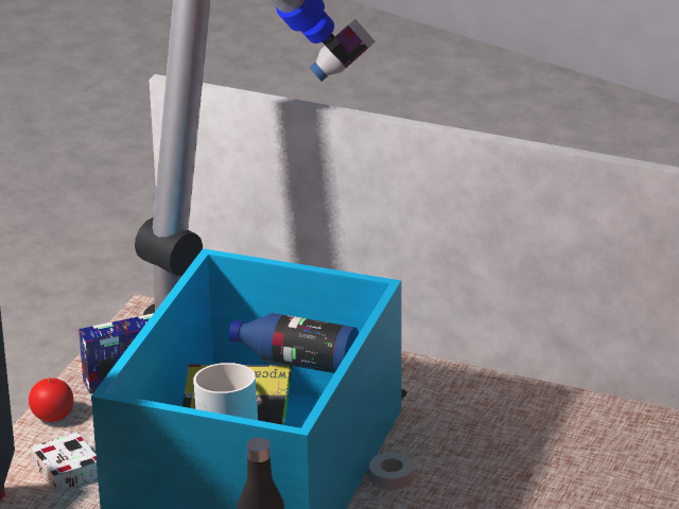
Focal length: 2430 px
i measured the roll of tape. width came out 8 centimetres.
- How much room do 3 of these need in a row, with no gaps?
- Going by the figure you gave, it's 24 centimetres.
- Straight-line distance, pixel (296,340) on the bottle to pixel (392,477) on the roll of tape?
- Going straight from pixel (296,340) on the bottle to pixel (392,477) on the roll of tape covers 30 centimetres.
